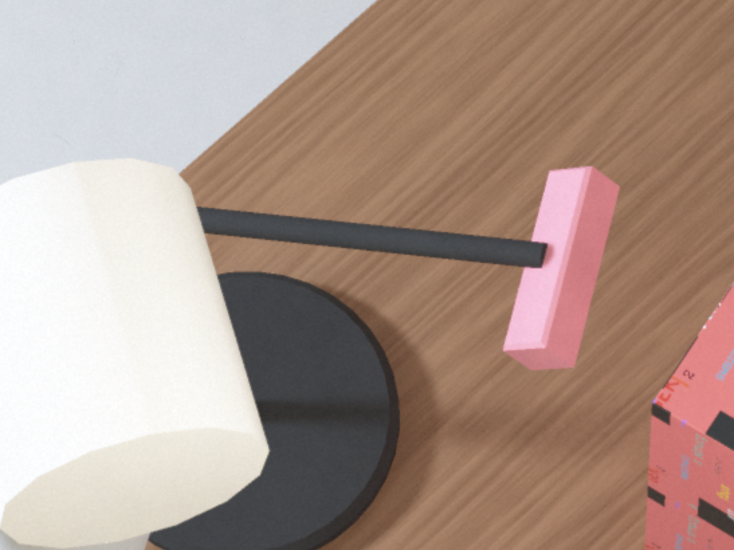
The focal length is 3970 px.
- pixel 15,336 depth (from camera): 1.4 meters
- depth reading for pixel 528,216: 2.1 meters
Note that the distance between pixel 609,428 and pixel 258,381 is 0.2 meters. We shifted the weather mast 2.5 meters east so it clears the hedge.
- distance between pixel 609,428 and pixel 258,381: 0.2 meters
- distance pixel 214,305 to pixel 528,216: 0.7 meters
